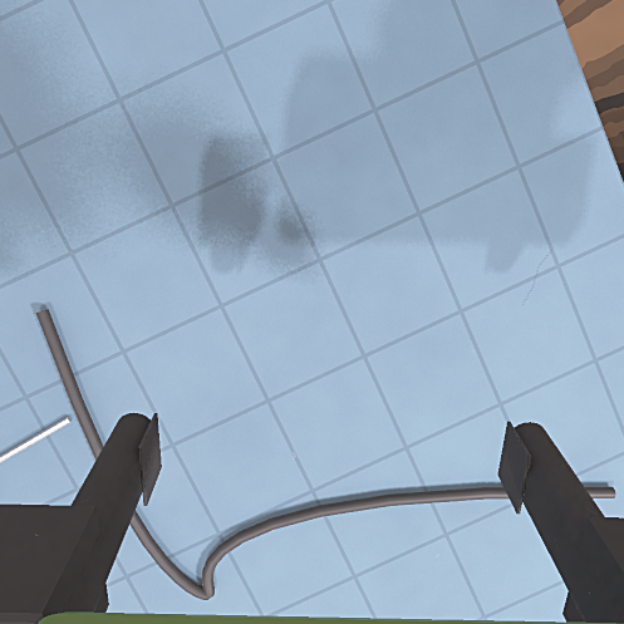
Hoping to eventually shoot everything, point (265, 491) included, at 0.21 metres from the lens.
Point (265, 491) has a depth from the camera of 0.261 metres.
